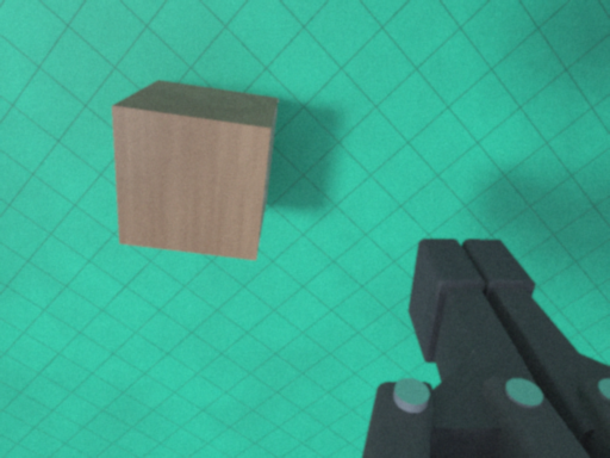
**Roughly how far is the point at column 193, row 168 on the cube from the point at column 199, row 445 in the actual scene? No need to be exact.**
About 17 cm apart.

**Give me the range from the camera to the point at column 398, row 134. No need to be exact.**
Maybe 15 cm.

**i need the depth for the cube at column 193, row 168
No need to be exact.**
That's 12 cm.

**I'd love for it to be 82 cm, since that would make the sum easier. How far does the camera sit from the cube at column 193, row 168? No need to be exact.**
I'd estimate 12 cm.

